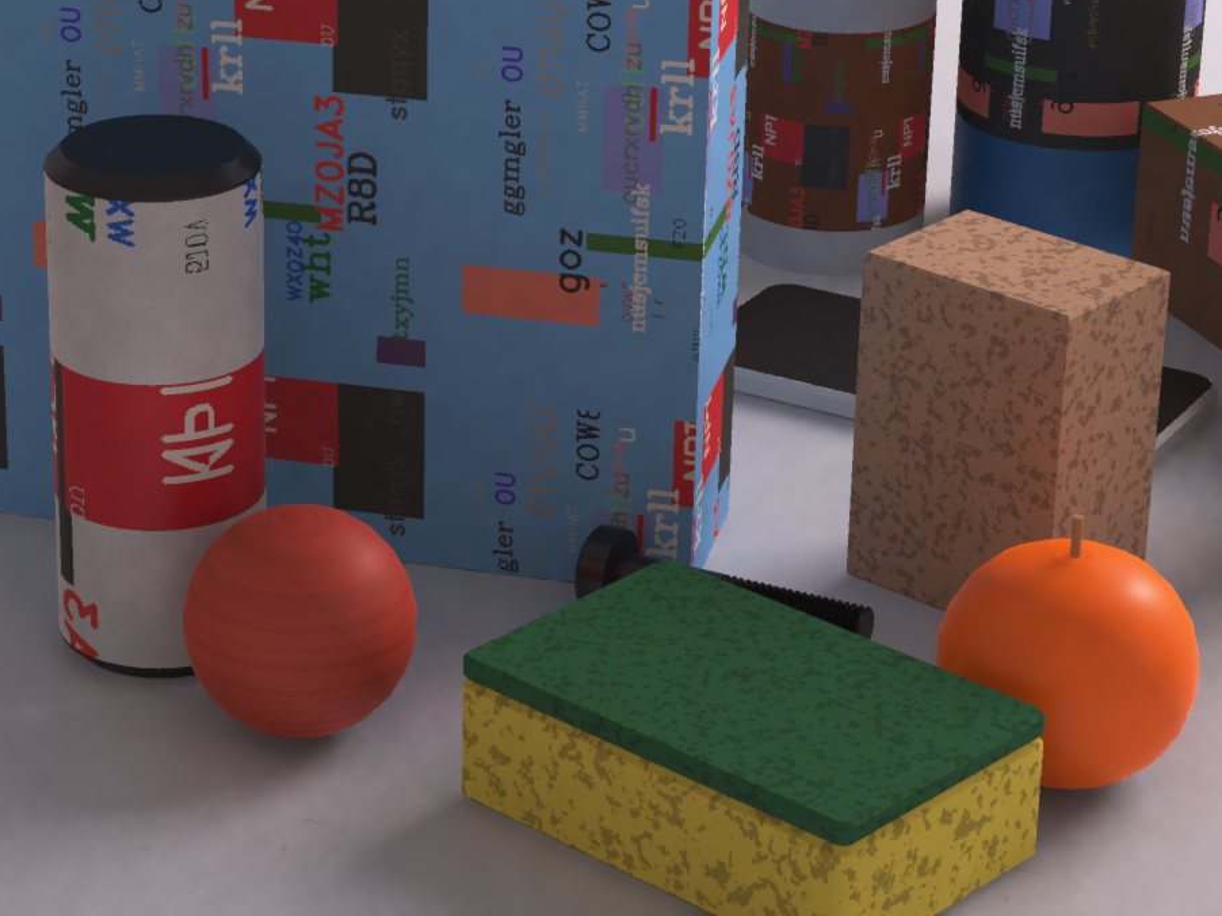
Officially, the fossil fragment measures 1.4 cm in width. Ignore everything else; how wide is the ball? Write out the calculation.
Depth ≈ 93.5 cm
Endpoints: (183, 621), (415, 621)
Apparent span = 415 - 183 = 232 px
Focal length ≈ 3910 px
True span = depth · apparent span / focal length = 93.5 · 232 / 3910 = 5.5 cm
